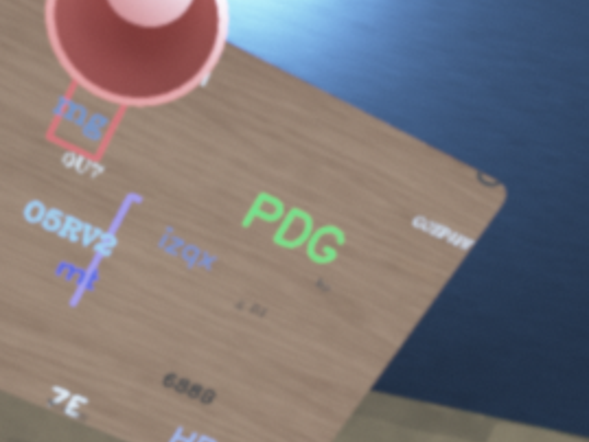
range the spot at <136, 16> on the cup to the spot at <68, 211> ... 111 mm
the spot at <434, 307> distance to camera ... 513 mm
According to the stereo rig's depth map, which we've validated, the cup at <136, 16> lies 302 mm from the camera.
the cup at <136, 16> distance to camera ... 302 mm
